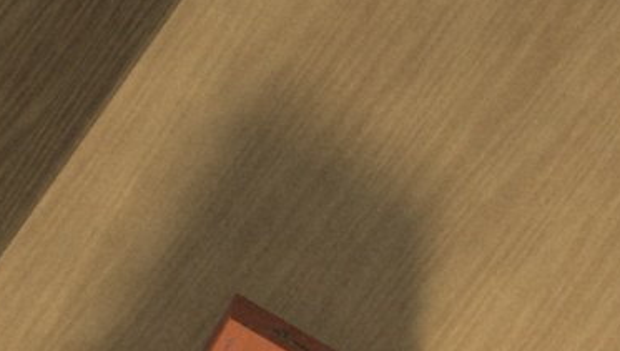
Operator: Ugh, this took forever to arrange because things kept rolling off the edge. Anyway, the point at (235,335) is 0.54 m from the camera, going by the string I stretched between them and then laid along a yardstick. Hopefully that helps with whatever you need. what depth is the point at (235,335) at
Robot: 0.54 m
